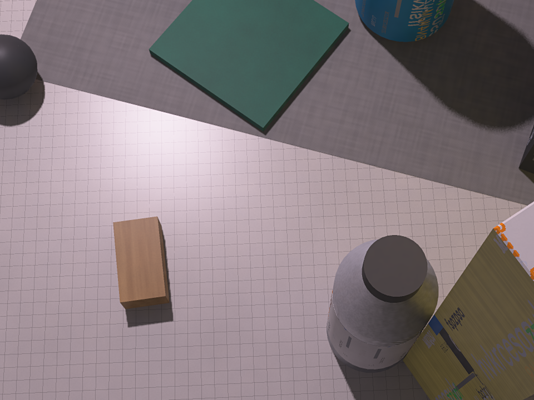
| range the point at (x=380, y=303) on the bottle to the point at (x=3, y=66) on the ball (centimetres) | 30.3 |
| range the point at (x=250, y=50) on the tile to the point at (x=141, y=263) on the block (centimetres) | 16.7 |
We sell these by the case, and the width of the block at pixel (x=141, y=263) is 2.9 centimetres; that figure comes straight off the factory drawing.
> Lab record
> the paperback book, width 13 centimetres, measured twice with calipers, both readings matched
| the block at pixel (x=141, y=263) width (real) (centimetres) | 2.9 |
